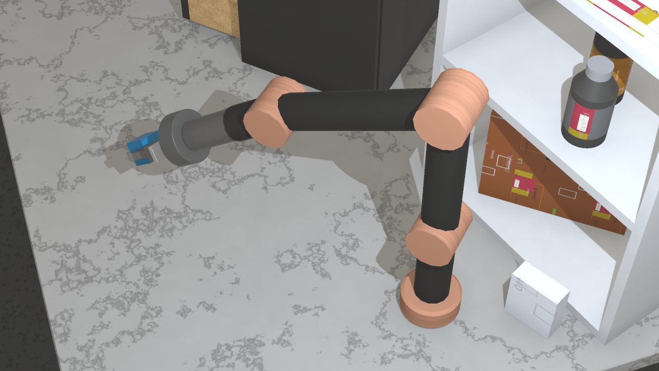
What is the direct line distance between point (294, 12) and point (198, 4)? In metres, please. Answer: approximately 0.2 m
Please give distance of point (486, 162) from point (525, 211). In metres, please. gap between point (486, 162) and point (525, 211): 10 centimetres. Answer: 0.1 m
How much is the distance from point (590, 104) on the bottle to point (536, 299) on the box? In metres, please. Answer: approximately 0.29 m
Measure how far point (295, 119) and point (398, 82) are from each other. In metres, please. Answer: approximately 0.47 m
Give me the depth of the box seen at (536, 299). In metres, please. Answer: approximately 1.54 m
